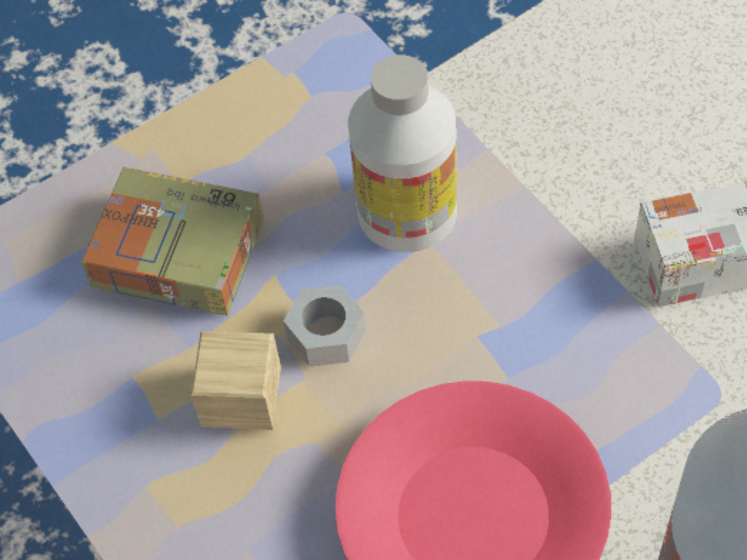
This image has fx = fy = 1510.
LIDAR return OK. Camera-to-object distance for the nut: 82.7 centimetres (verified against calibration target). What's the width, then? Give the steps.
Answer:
Distance from the camera = 82.7 cm (as stated)
Opposite edges: (285, 330), (364, 321)
Apparent size = √((364 − 285)² + (330 − 321)²) = 80 px
Physical size = distance from the camera × apparent size / focal length = 82.7 × 80 / 1510 = 4.4 cm
